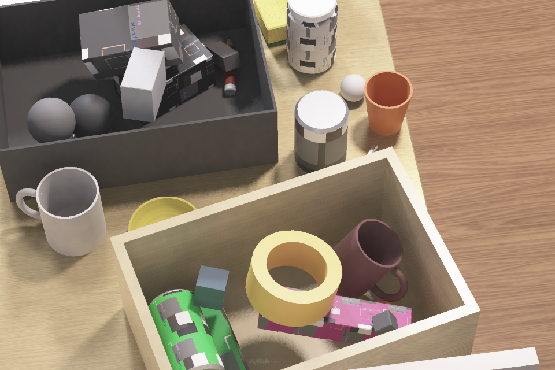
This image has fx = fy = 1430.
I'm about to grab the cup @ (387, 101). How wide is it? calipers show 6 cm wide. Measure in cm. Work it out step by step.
Physical size ≈ 6.0 cm, as given
Answer: 6.0 cm
